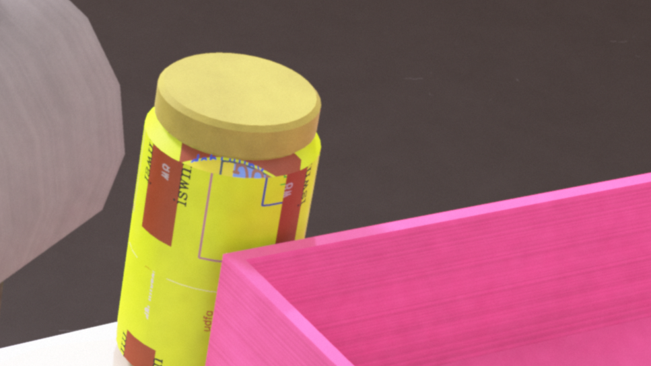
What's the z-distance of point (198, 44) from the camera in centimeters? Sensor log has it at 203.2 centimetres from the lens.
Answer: 203.2 centimetres.
